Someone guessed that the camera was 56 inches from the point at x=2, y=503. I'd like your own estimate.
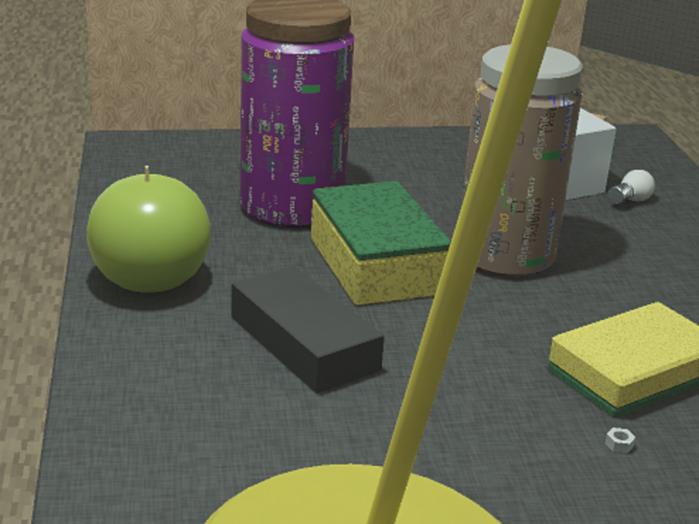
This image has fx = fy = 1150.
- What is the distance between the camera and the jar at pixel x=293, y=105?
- 31 inches
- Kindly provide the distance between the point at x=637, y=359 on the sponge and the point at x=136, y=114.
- 28.7 inches
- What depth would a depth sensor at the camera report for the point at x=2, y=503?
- 68.8 inches
